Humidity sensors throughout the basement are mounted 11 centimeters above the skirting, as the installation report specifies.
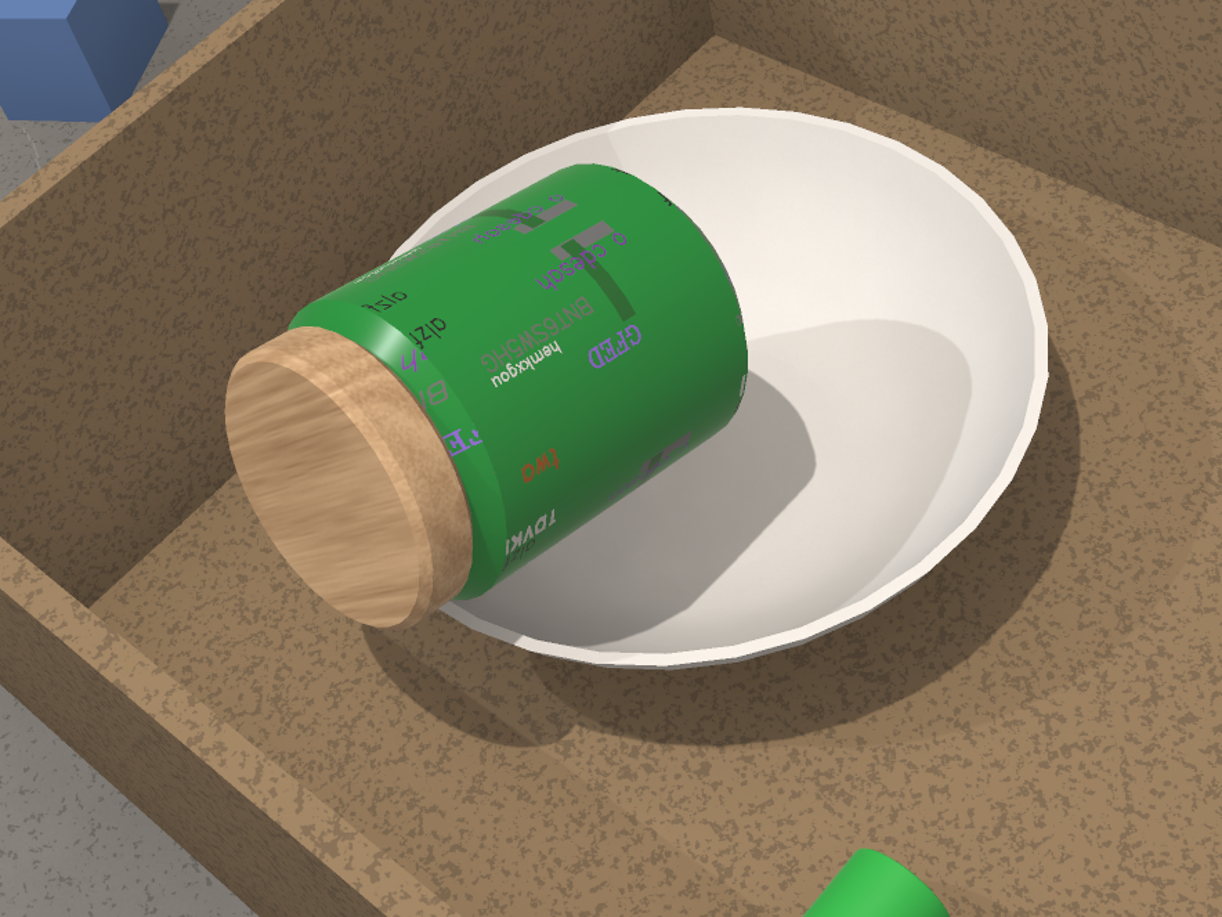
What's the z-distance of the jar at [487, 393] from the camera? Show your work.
Real size ≈ 7.1 cm
Edges: (400, 255), (581, 526)
Apparent size = sqrt((581 - 400)^2 + (526 - 255)^2) = 326 px
Focal length ≈ 1920 px
Depth = focal length * real size / apparent size = 1920 * 7.1 / 326 = 41.8 cm
